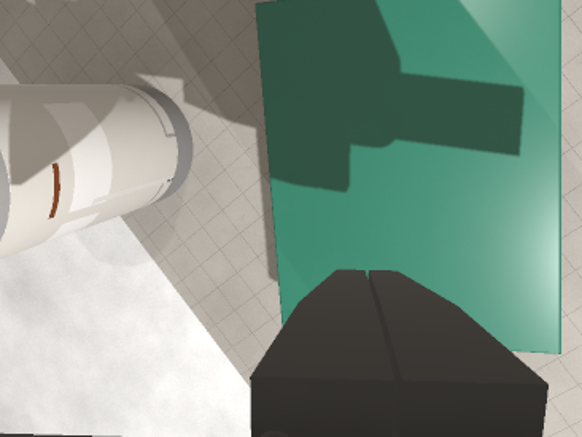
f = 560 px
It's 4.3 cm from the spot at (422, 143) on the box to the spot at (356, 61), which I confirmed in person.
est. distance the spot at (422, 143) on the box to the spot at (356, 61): 4.3 cm
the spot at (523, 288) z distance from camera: 22.5 cm
